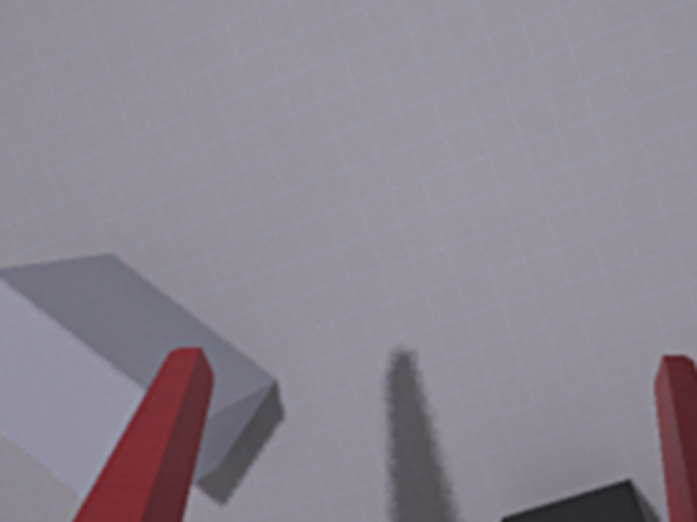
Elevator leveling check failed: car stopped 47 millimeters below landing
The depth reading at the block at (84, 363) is 197 millimeters.
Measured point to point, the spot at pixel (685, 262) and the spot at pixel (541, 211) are 39 millimeters apart.
